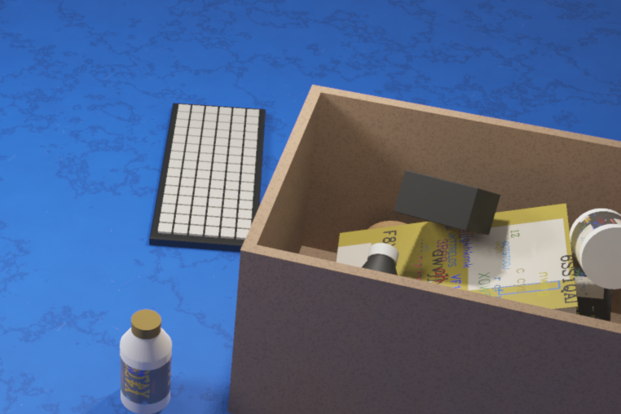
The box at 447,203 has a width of 42mm.
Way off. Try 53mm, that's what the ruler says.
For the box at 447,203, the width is 53mm.
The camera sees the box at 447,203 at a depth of 1438mm.
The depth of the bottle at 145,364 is 1458mm.
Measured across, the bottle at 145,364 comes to 64mm.
